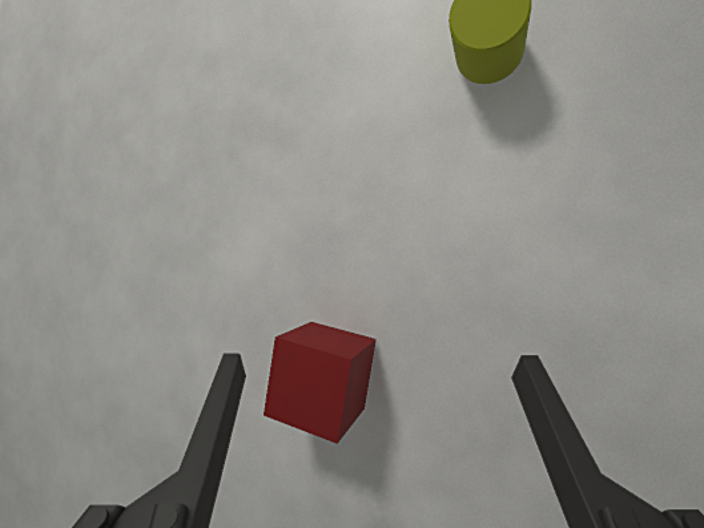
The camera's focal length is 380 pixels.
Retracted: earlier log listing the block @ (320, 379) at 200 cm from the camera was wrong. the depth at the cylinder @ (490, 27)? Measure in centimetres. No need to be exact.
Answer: ~14 cm
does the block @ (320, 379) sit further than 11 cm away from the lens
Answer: Yep
